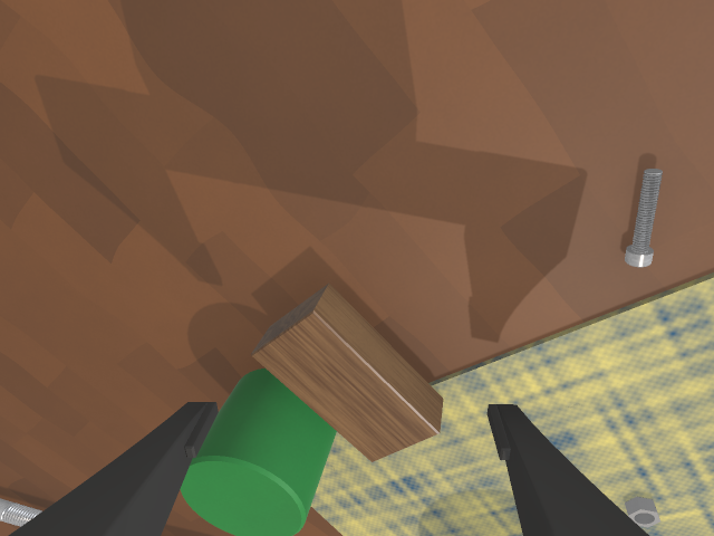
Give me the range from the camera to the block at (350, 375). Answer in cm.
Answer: 13.5
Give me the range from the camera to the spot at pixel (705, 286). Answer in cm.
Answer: 10.9
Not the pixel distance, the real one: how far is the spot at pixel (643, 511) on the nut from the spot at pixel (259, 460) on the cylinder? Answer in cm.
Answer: 13.5
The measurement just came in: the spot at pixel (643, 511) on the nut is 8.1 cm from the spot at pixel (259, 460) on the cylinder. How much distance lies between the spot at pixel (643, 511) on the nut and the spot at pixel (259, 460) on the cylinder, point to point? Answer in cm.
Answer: 8.1
